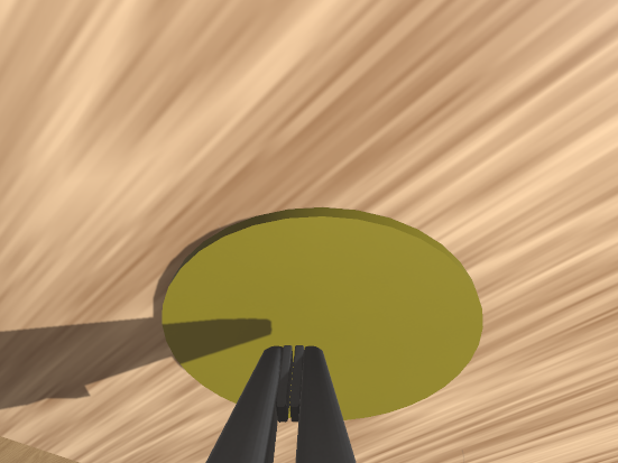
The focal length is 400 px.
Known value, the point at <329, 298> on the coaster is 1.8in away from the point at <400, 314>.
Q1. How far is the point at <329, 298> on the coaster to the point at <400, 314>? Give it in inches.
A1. 1.8in

